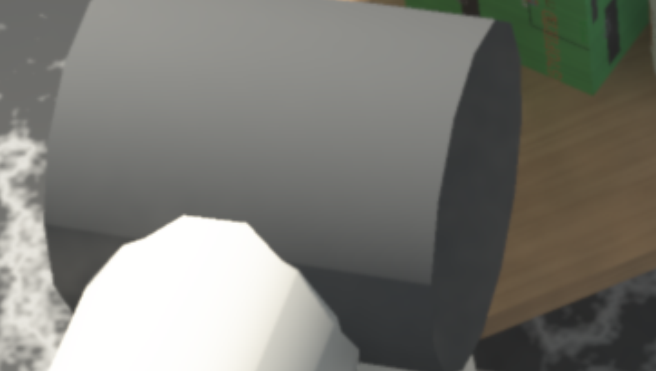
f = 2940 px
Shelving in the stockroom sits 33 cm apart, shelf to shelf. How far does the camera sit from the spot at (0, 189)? Approximately 132.7 cm
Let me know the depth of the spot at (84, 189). Approximately 83.6 cm
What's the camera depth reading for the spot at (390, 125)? Approximately 81.5 cm
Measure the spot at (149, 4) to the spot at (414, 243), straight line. Approximately 11 cm
